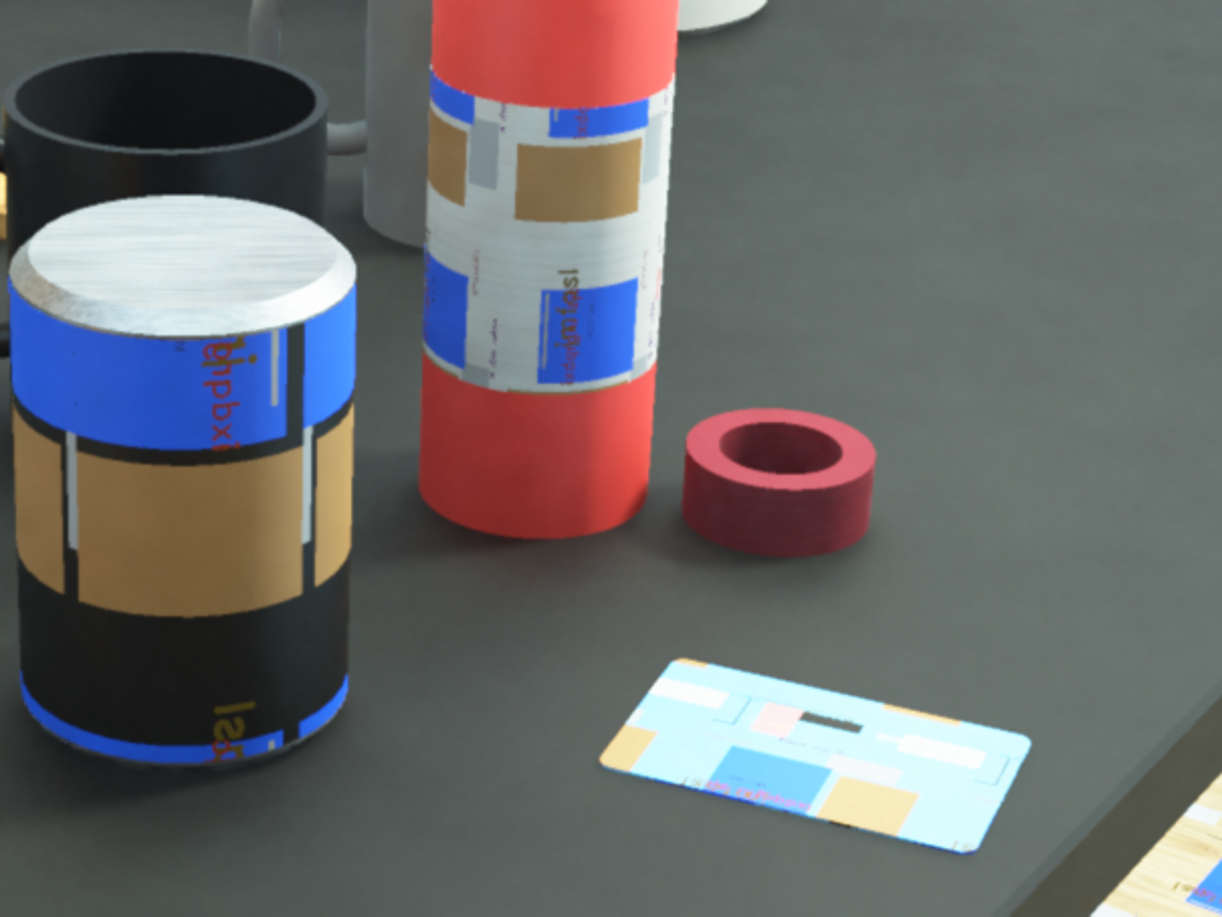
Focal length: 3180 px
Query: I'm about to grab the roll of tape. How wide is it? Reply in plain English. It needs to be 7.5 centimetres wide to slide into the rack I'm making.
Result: My estimate is 4.8 centimetres.
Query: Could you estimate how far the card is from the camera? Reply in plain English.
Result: Roughly 71.3 centimetres from the viewpoint.
